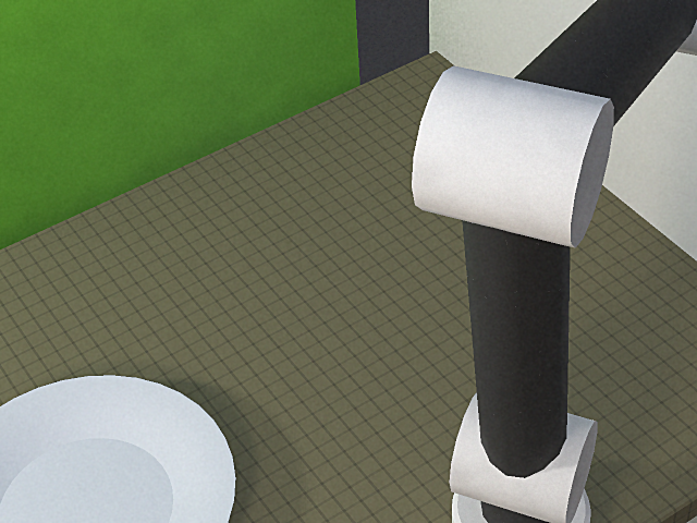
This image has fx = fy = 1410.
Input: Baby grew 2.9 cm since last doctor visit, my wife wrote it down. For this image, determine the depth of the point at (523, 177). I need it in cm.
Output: Roughly 69.3 centimetres
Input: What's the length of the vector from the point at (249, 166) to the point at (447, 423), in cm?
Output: Roughly 37 centimetres
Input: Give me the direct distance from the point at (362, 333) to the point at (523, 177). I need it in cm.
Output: Roughly 53.7 centimetres
